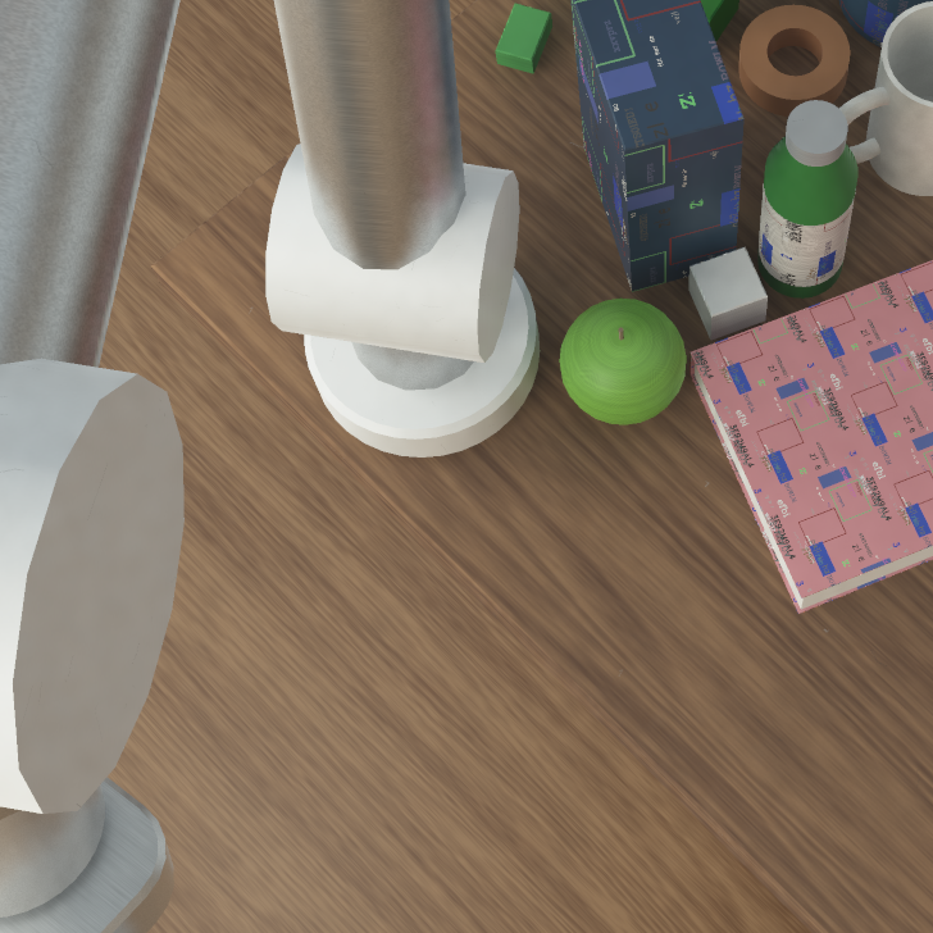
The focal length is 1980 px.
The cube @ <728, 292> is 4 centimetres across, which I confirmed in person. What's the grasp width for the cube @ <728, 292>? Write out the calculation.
Real size: about 4.0 cm (your figure)
So the width is 4.0 cm.
